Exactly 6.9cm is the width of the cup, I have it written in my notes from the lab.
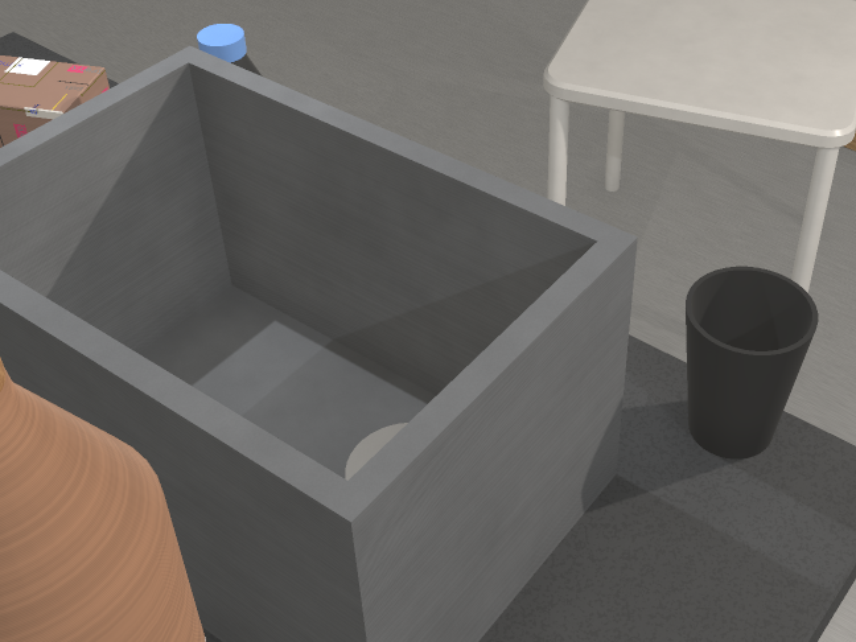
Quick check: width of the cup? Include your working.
Real size = 6.9 cm (as stated)
Answer: 6.9 cm
